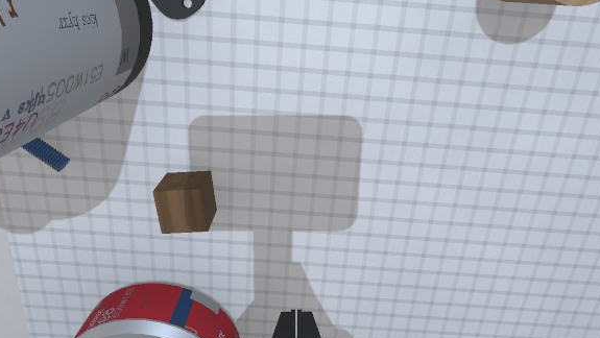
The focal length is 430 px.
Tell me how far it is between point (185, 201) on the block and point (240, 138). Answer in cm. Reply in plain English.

The 3D distance between point (185, 201) on the block and point (240, 138) comes to 3.7 cm.

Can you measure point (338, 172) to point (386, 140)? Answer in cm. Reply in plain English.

Point (338, 172) and point (386, 140) are 2.7 cm apart.

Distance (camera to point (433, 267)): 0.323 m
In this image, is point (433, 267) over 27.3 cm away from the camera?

Yes

